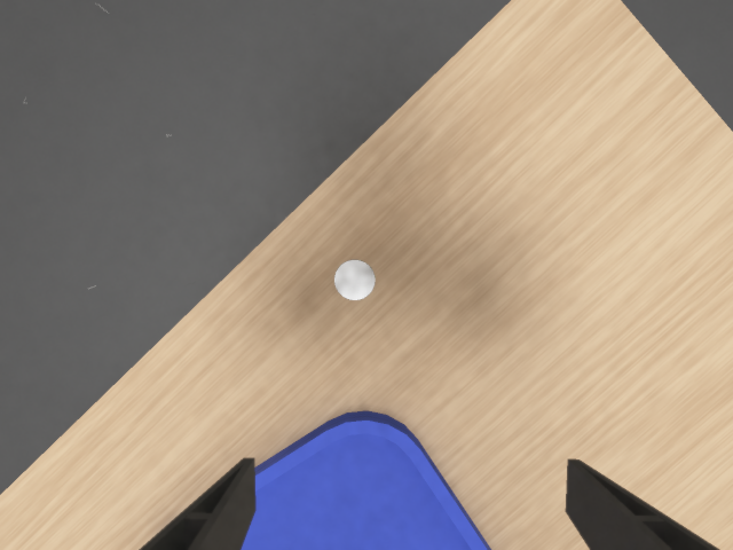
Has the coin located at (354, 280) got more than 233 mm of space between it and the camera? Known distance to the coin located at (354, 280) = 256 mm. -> Yes.
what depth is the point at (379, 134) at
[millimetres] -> 251
